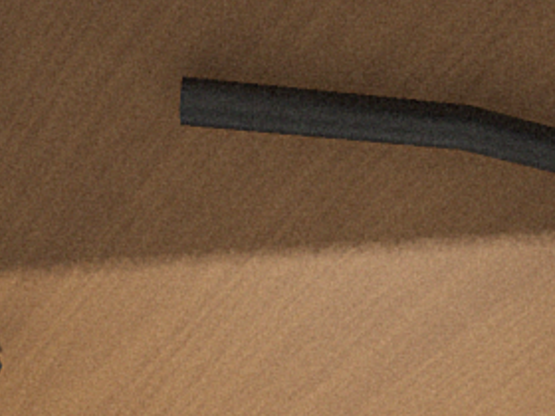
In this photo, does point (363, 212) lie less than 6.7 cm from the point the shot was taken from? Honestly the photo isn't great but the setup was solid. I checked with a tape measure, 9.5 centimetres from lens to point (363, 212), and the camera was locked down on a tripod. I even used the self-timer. no
